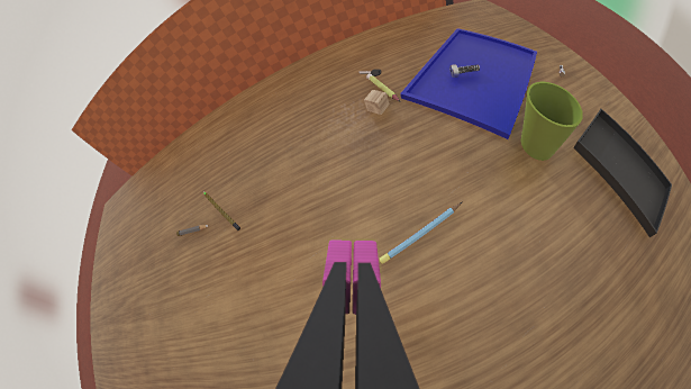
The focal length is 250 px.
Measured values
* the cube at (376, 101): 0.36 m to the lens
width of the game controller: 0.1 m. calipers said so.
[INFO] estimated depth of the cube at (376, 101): 0.36 m.
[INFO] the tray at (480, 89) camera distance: 0.343 m.
